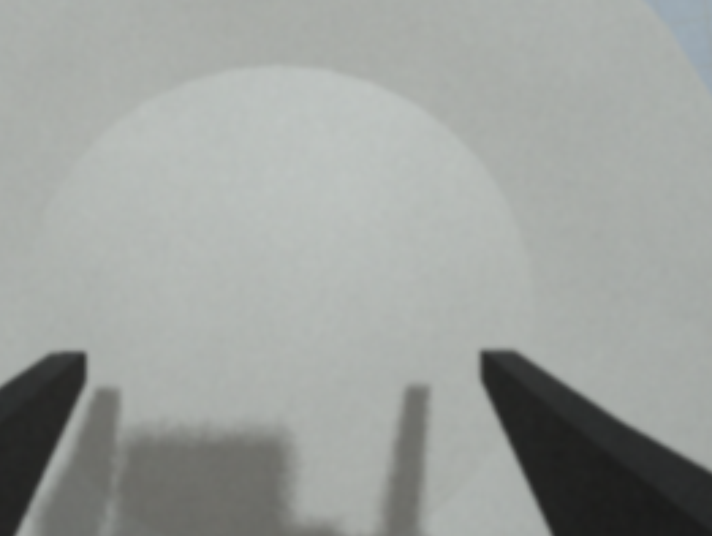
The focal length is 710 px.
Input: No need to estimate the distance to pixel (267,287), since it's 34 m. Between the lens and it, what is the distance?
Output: That 34 m doesn't fit this picture. I'd estimate 0.208 m.
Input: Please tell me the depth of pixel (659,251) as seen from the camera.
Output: 0.204 m.
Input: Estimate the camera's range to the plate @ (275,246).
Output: 0.206 m.
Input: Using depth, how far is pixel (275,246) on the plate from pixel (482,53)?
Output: 0.079 m.
